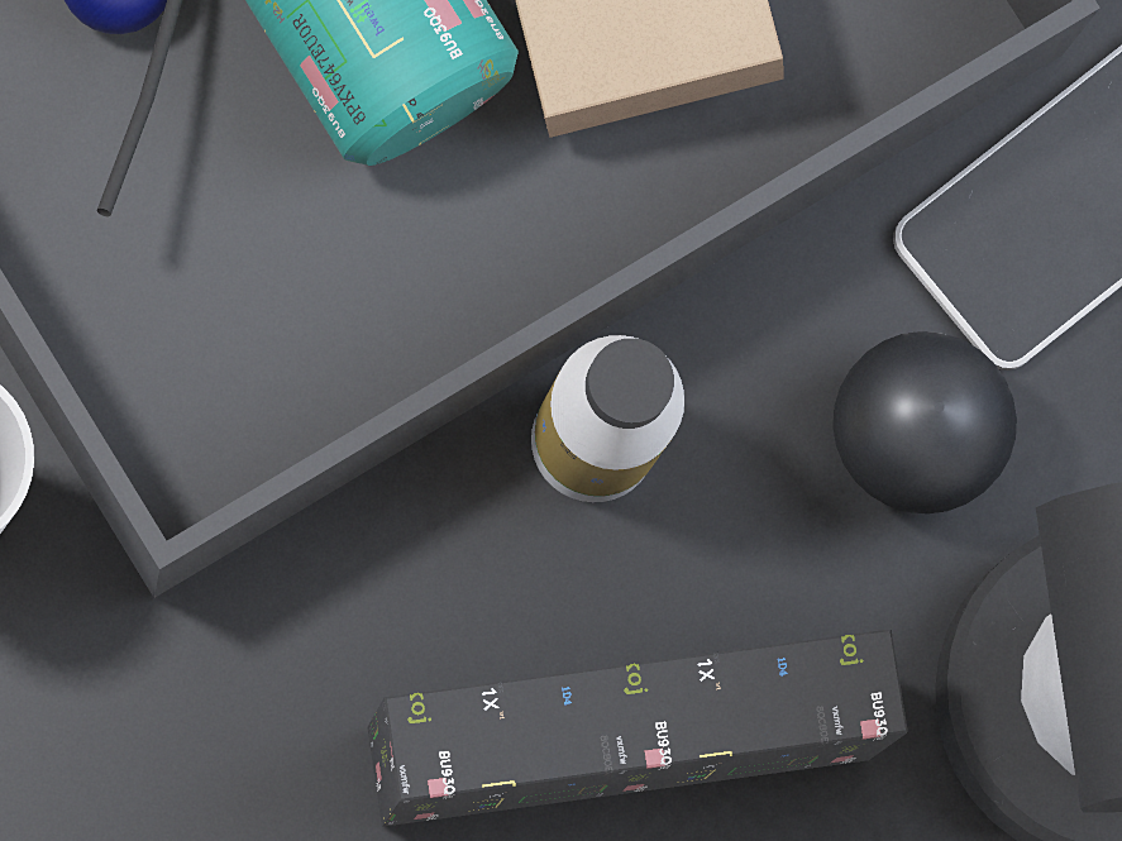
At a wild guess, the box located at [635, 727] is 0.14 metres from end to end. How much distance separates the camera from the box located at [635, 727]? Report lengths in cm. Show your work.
Real size ≈ 18.9 cm
Opposite edges: (373, 763), (901, 691)
Size in the image = √((901 − 373)² + (763 − 691)²) = 533 px
Focal length ≈ 5630 px
Depth = focal length × real size / size in the image = 5630 × 18.9 / 533 = 199.6 cm
